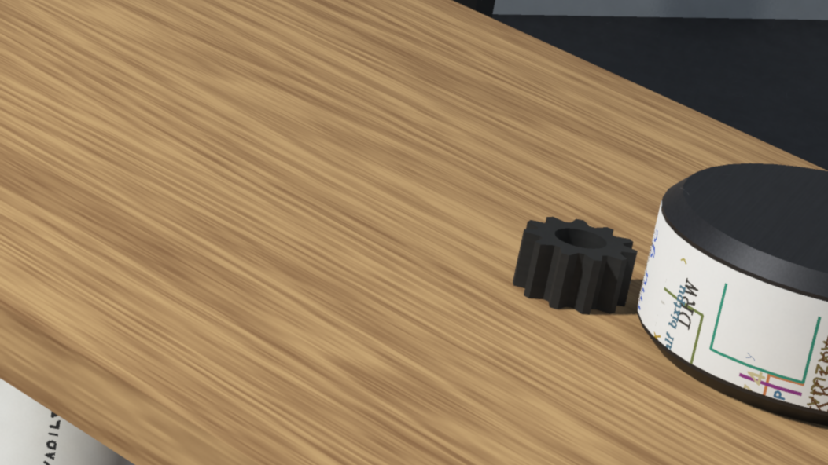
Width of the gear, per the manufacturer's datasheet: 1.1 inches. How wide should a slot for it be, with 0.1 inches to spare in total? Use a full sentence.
It works out to 1.2 inches.
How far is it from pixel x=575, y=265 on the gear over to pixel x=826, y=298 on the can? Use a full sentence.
Measured in 3D, the distance from pixel x=575, y=265 on the gear to pixel x=826, y=298 on the can is 3 inches.
